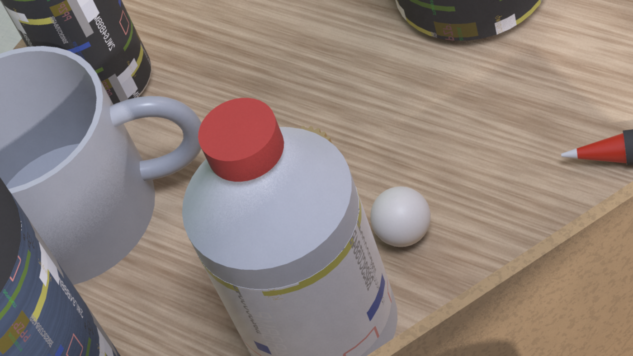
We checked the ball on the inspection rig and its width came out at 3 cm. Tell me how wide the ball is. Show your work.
Physical size = 3.0 cm (your figure)
There's nothing to calculate: the width is 3.0 cm.
